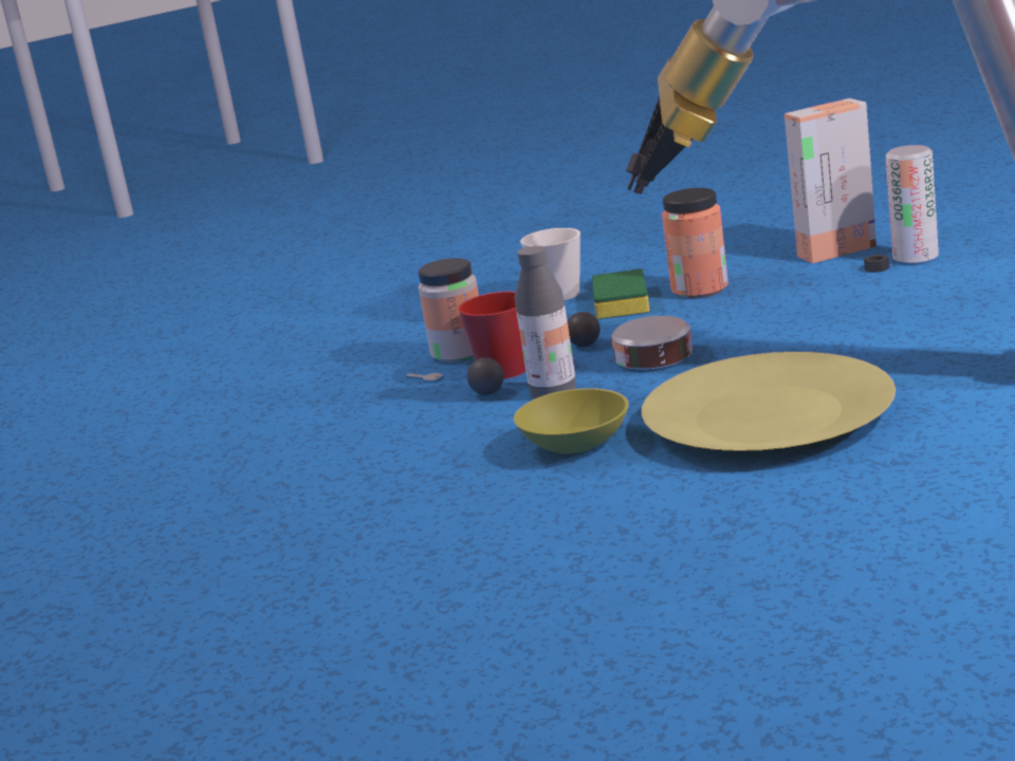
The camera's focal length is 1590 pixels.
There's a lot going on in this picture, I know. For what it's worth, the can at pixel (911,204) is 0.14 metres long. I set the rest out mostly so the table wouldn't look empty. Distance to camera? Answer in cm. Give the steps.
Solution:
True size ≈ 14.0 cm, as given
Endpoints: (908, 146), (916, 264)
Size in the image = √((916 − 908)² + (264 − 146)²) = 118 px
Depth = focal length × true size / size in the image = 1590 × 14.0 / 118 = 188.6 cm
